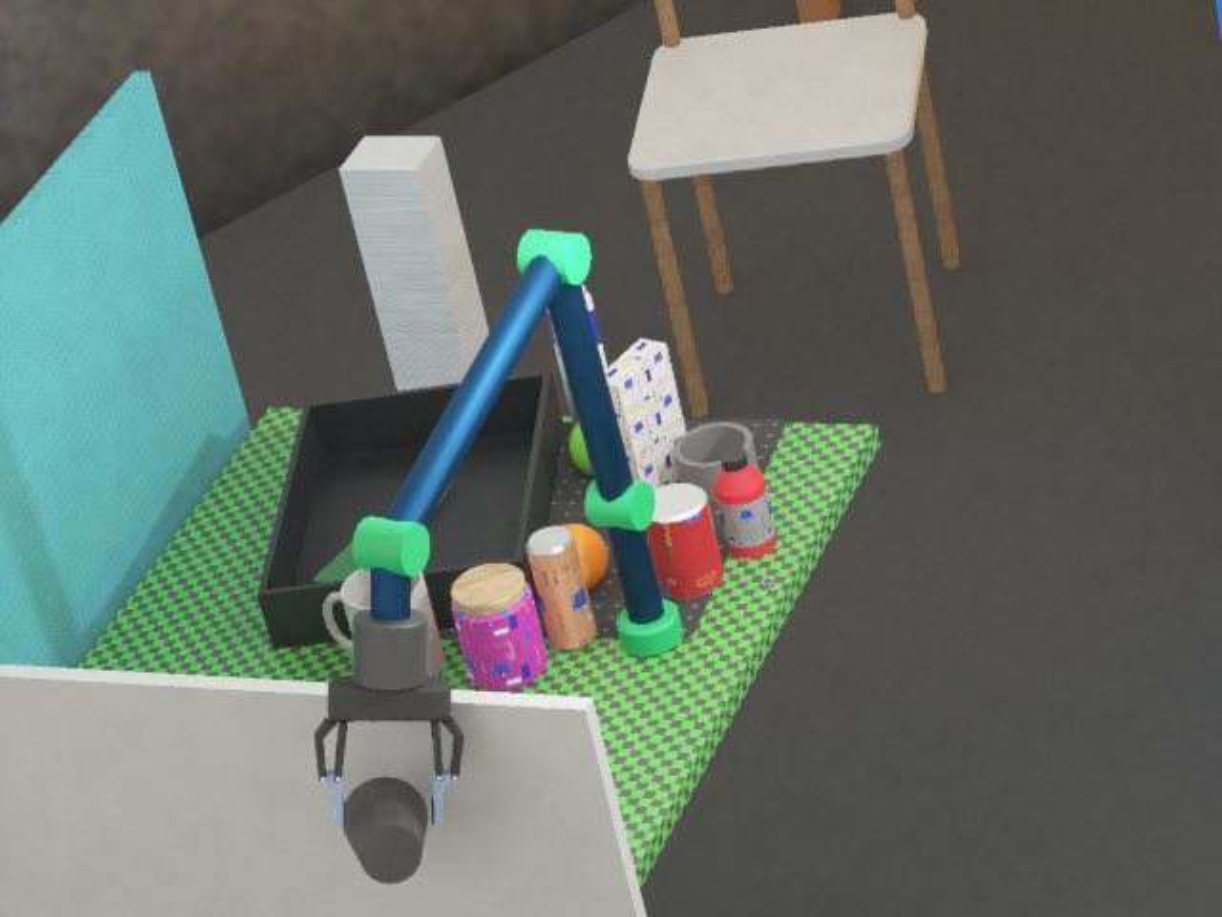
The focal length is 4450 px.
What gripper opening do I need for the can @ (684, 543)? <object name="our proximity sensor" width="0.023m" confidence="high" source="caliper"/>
roughly 0.07m
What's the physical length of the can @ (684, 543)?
roughly 0.12m
